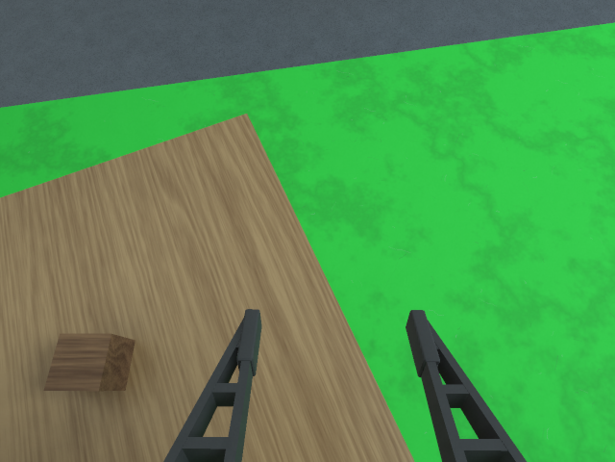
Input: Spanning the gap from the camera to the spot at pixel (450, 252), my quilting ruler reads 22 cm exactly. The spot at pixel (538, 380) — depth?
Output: 19 cm
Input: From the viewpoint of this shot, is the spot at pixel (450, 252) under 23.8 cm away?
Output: Yes
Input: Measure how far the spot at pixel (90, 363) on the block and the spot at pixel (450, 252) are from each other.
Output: 20.7 cm
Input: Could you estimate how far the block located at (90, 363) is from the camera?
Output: 17 cm
